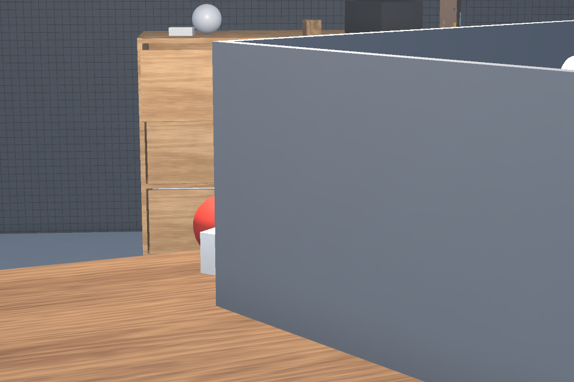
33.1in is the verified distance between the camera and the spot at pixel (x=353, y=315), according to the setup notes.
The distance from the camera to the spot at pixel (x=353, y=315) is 33.1in.
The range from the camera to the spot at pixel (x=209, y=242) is 41.7in.
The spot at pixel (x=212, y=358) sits 33.1in from the camera.
